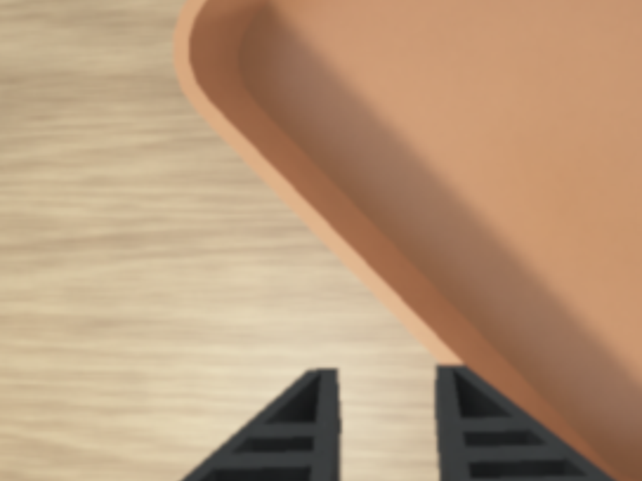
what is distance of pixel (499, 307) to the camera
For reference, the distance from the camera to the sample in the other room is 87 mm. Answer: 410 mm.
